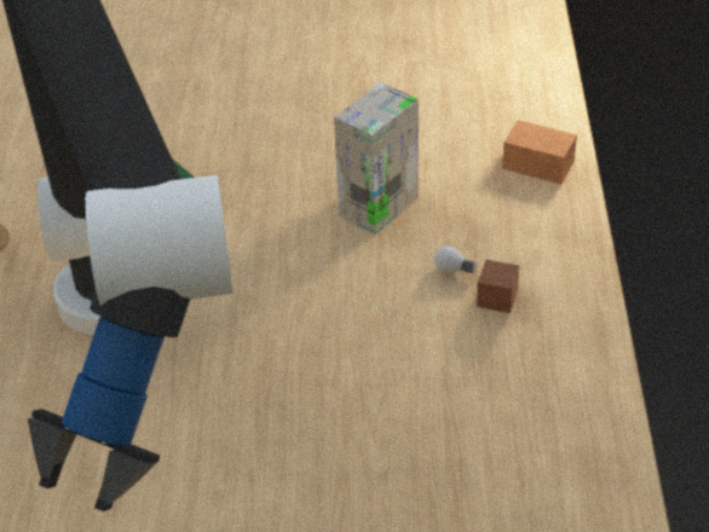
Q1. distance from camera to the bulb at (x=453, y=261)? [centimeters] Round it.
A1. 172

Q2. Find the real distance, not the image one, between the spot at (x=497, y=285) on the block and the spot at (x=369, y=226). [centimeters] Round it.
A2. 22

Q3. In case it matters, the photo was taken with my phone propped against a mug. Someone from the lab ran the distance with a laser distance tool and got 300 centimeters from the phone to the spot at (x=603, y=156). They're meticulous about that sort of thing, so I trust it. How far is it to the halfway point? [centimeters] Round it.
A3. 150

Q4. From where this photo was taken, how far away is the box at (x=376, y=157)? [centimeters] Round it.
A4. 174

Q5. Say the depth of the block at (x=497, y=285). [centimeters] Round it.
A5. 169

